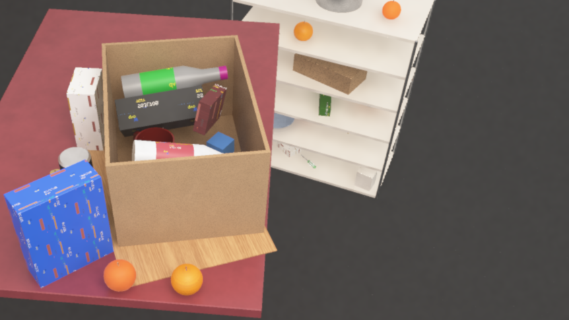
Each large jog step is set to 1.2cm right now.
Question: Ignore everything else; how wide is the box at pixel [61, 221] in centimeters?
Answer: 16.7cm

